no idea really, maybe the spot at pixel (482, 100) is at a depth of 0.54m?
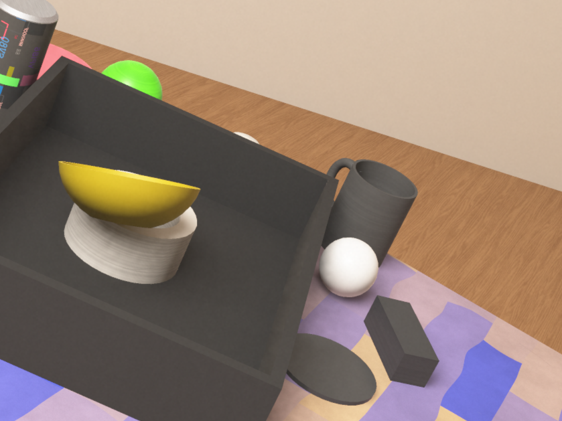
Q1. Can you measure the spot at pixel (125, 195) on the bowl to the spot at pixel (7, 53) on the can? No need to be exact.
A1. 0.28m

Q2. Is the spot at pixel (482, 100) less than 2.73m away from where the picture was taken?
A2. no

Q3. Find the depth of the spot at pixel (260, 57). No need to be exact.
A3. 4.08m

